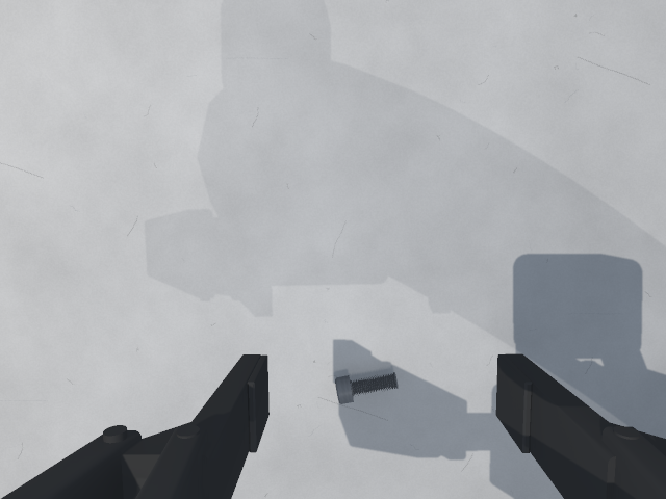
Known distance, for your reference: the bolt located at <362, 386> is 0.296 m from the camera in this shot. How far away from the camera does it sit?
0.296 m

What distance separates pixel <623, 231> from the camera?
~0.299 m

